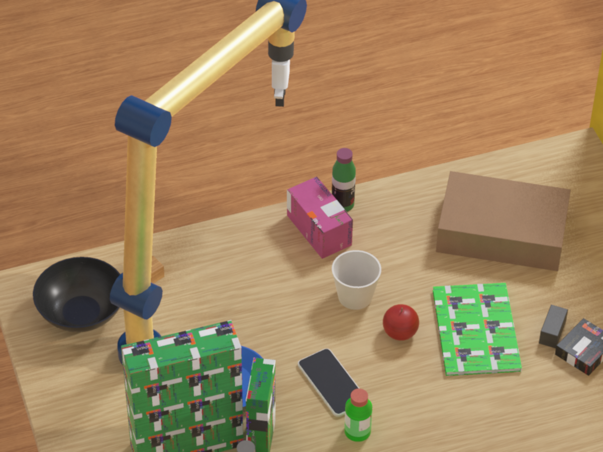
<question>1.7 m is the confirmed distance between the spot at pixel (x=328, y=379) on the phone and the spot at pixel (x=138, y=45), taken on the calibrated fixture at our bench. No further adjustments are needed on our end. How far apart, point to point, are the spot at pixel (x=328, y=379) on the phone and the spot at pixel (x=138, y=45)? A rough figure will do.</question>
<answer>1.7 m.</answer>
